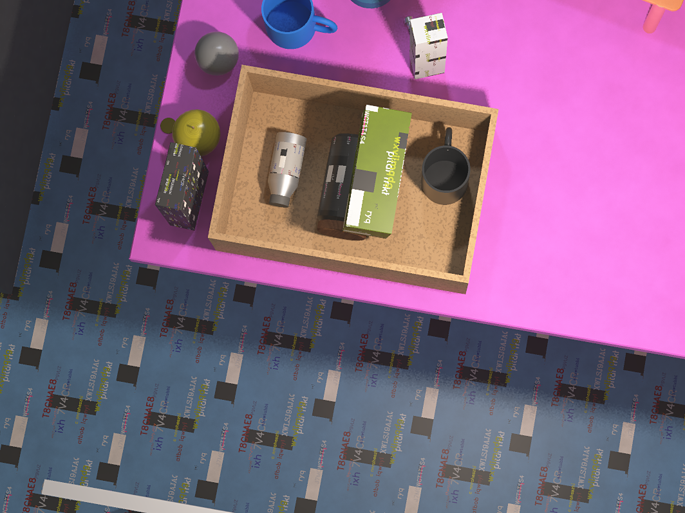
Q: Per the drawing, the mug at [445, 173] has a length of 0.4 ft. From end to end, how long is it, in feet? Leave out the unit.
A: 0.4
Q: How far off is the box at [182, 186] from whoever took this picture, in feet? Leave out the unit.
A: 9.4
